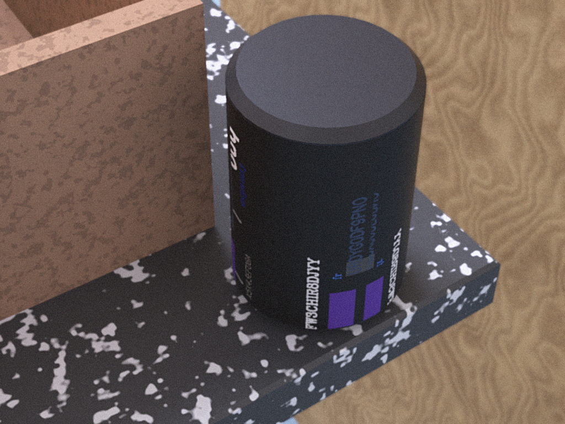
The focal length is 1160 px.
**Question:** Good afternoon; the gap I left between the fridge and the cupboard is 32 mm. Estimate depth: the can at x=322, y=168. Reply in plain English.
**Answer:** Estimated at 408 mm.

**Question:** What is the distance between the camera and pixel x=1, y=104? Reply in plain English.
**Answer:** Roughly 411 mm.

